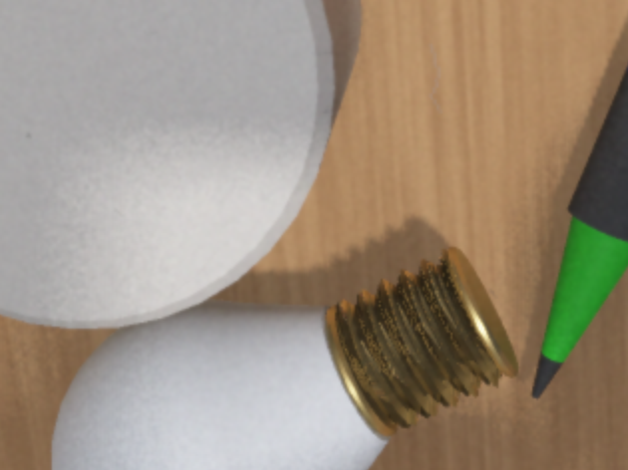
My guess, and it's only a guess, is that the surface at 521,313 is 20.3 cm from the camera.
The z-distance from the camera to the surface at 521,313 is 13.6 cm.
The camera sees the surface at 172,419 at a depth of 10.9 cm.
